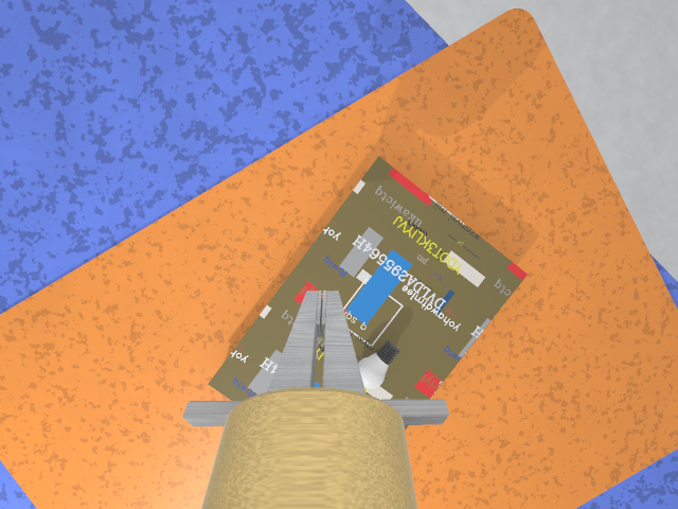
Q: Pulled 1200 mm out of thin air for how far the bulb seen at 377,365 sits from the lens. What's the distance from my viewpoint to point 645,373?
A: Its depth is about 227 mm.
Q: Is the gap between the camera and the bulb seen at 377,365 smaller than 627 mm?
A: yes
